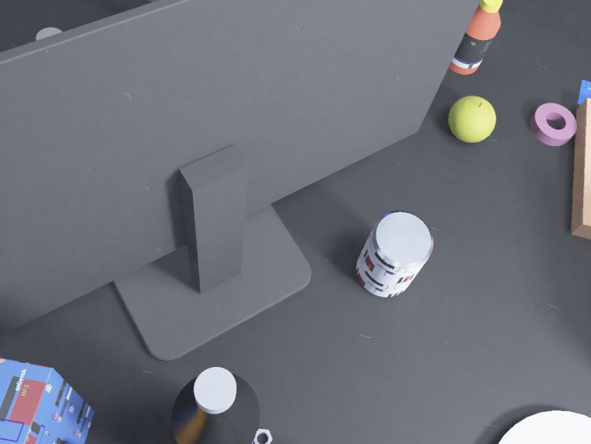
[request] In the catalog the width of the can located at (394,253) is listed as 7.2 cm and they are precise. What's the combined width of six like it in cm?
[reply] 43.2
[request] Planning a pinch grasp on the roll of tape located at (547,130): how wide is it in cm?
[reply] 6.9
